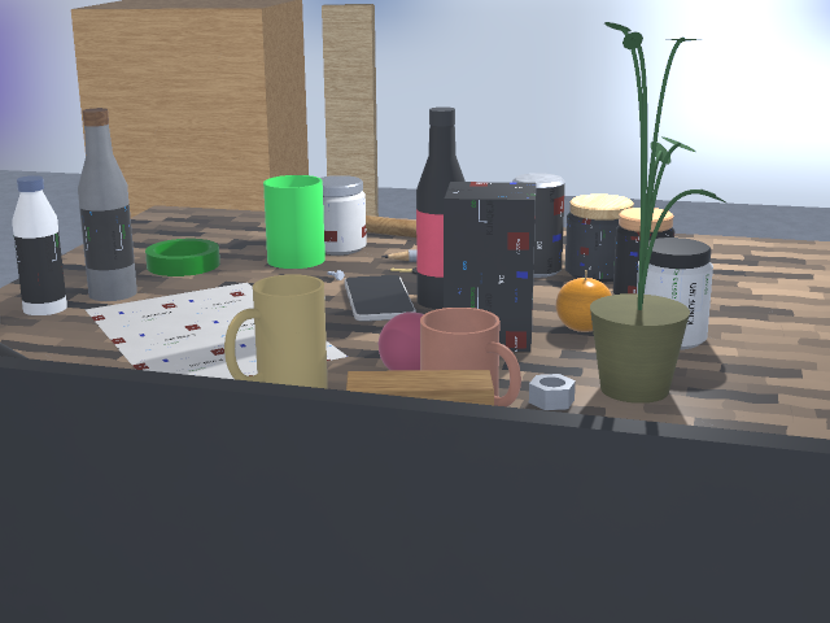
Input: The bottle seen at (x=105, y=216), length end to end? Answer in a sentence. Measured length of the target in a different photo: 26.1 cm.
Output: It comes to about 23.5 cm.
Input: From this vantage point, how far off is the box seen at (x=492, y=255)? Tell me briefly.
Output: Approximately 119.9 cm.
